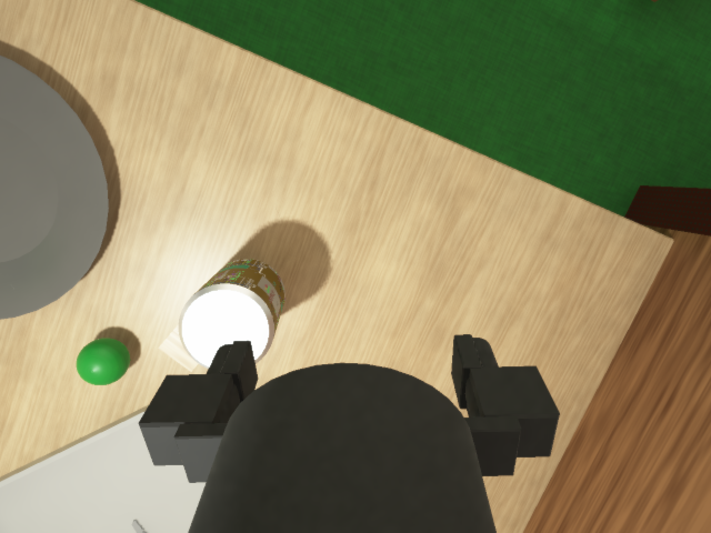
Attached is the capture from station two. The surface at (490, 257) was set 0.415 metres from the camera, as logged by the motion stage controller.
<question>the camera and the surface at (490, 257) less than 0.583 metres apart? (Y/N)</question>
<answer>Y</answer>
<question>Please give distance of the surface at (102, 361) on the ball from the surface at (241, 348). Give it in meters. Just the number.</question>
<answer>0.277</answer>
